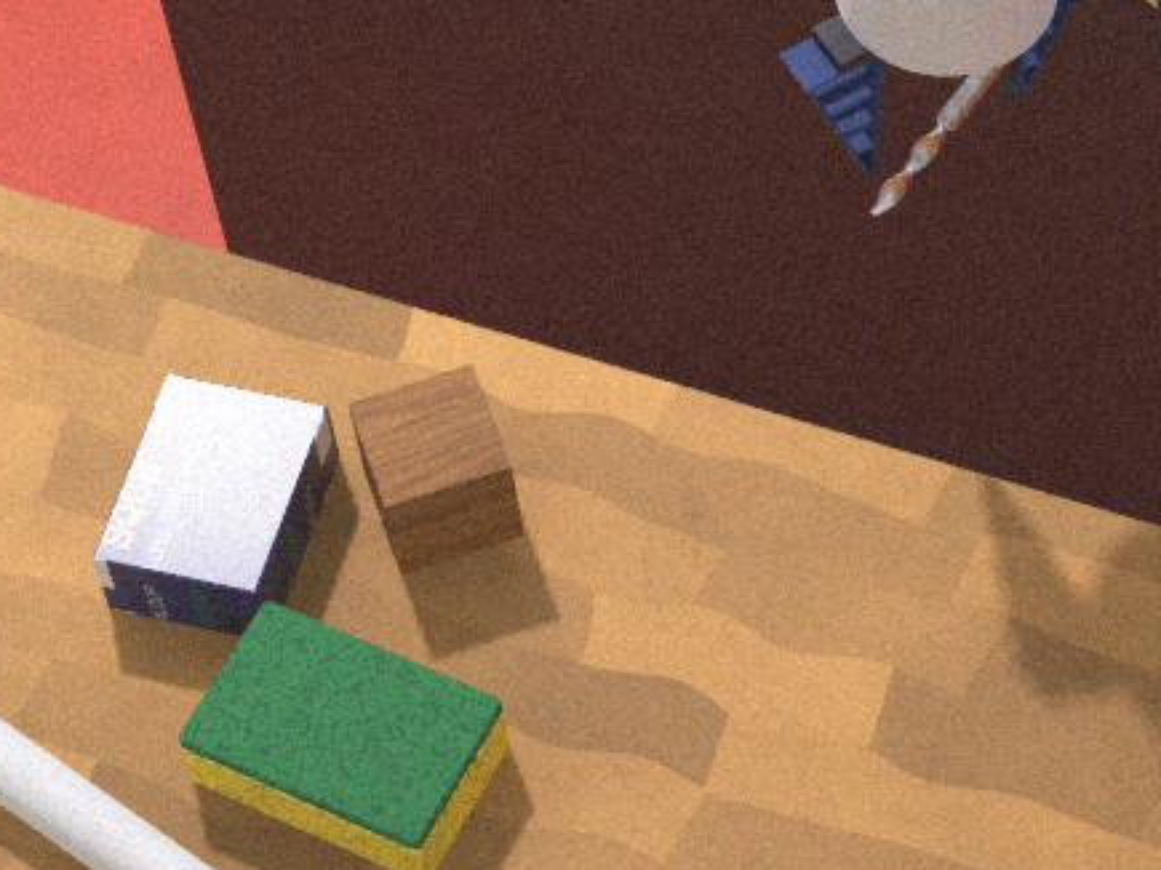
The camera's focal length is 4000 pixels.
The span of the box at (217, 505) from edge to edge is 7cm.
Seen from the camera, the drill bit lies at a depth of 145cm.
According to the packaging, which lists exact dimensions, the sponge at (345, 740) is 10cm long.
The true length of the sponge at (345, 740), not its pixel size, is 10cm.
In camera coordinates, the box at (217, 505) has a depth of 143cm.
